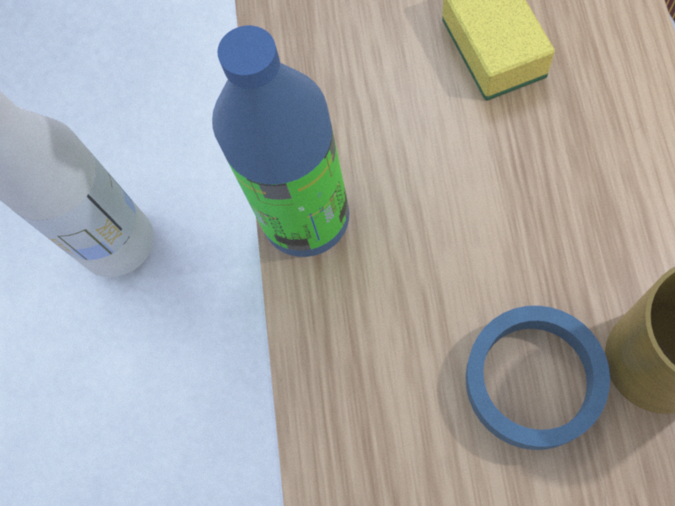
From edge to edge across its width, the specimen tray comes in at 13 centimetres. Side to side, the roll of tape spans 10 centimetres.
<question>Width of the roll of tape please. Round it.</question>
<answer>10 centimetres</answer>
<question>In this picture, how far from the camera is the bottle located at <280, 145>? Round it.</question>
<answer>43 centimetres</answer>
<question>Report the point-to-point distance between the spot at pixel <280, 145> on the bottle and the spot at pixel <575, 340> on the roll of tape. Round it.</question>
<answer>25 centimetres</answer>
